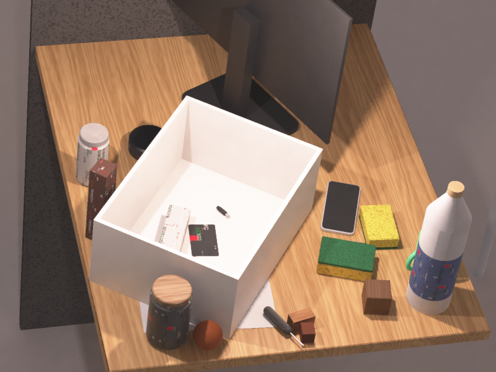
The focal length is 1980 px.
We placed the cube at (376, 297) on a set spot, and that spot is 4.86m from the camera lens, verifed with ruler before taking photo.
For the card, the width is 0.07m.
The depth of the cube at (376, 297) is 4.86m.
